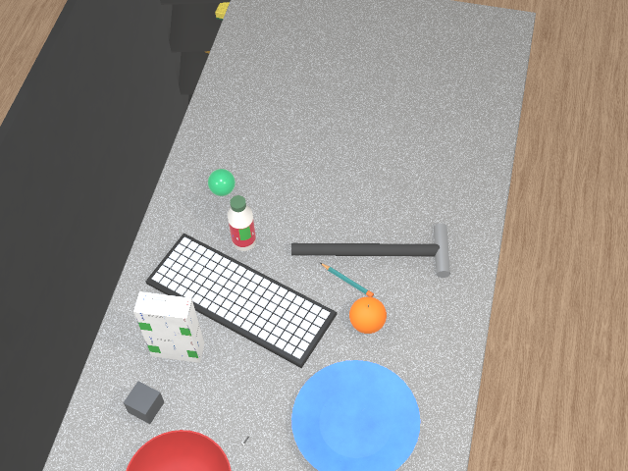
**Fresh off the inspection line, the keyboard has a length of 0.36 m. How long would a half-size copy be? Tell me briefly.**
That would be 0.18 m.

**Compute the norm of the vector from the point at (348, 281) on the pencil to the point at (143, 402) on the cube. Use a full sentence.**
A straight line from the point at (348, 281) on the pencil to the point at (143, 402) on the cube would be 0.46 m long.

